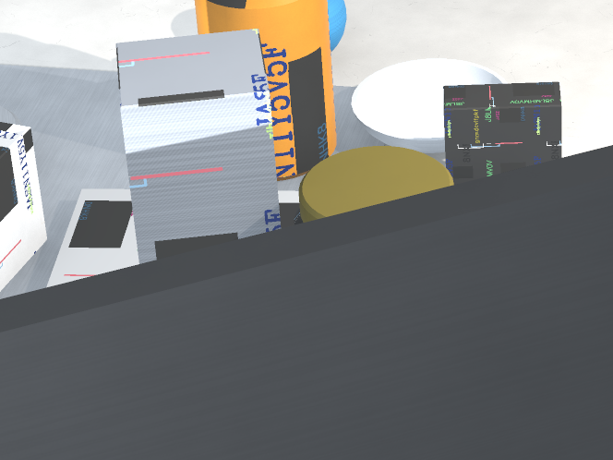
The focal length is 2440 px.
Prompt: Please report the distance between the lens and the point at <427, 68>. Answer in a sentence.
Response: The depth is 159.3cm.

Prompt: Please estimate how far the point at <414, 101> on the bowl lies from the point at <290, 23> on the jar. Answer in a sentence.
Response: That's roughly 15.2cm.

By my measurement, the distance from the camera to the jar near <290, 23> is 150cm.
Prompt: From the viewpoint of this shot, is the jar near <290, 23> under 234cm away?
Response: Yes.

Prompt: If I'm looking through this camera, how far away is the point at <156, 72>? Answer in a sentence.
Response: The depth is 126.7cm.

